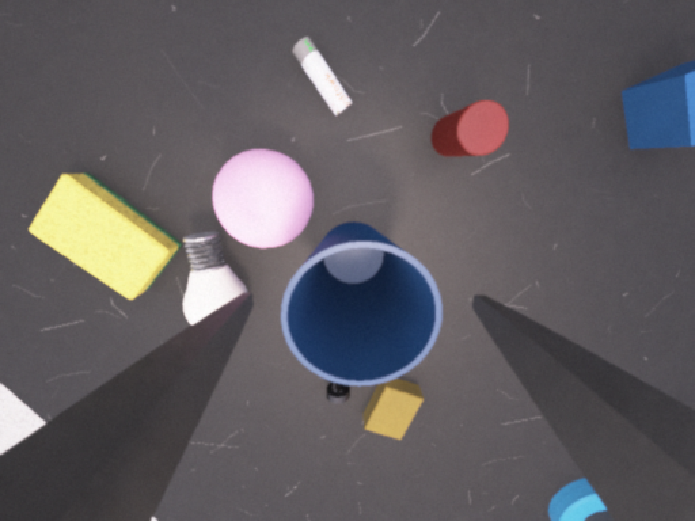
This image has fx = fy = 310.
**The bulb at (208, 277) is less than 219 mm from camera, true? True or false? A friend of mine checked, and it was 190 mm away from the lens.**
true

